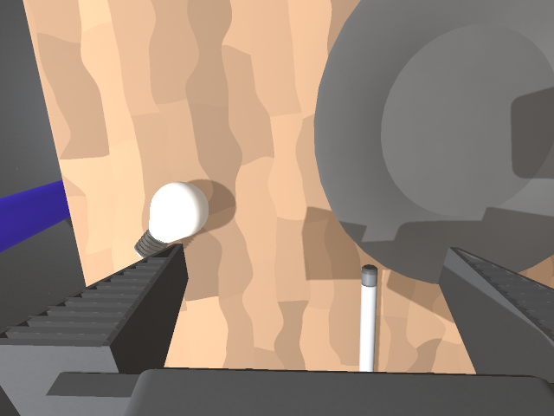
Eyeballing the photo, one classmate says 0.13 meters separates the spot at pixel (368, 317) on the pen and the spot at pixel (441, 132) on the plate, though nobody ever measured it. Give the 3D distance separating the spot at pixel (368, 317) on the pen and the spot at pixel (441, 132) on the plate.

0.119 meters

